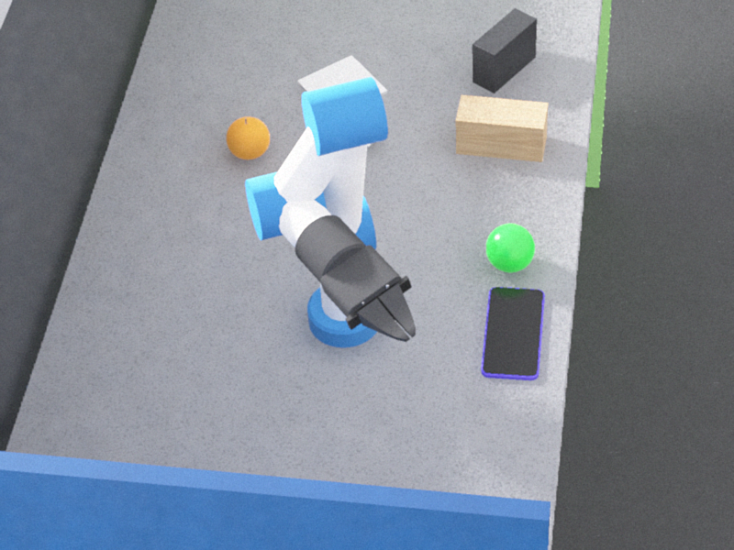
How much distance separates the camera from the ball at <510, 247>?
256 cm
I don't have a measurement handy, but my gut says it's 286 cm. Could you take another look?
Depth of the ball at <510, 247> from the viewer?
256 cm
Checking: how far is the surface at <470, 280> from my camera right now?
260 cm
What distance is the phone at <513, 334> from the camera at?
252 cm
